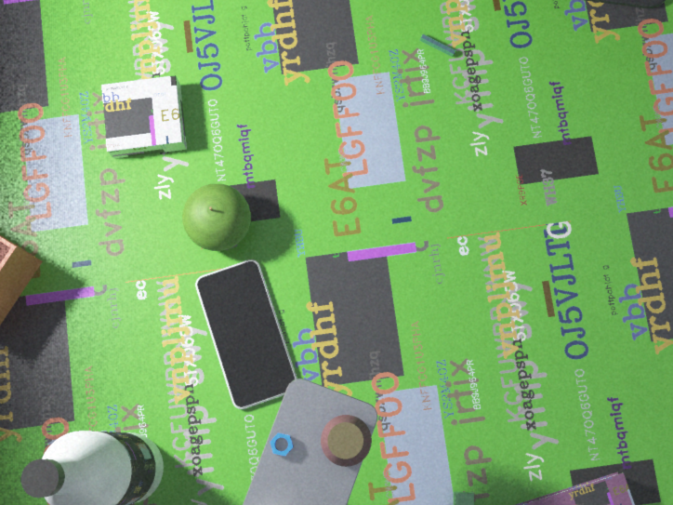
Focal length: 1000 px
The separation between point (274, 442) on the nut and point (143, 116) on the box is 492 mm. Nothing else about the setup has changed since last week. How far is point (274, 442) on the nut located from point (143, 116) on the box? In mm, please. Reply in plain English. That's given as 492 mm.
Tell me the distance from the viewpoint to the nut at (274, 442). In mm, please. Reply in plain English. It's 1098 mm away.
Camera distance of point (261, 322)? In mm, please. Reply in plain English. That's 1305 mm.
